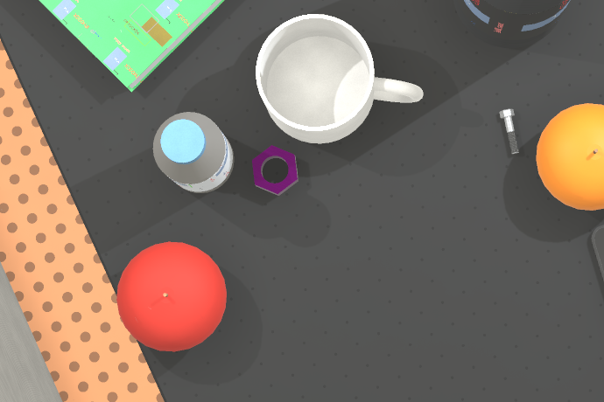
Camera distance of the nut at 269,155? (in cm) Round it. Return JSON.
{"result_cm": 149}

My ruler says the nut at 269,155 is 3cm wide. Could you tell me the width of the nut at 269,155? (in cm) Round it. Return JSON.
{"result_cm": 3}

